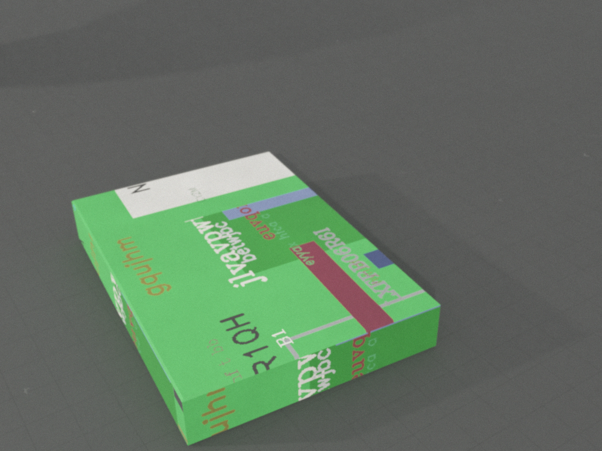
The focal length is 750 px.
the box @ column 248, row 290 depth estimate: 0.272 m.
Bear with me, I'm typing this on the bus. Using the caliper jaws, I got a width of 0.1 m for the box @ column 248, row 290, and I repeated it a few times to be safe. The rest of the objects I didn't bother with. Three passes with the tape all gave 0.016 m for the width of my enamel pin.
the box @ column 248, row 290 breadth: 0.1 m.
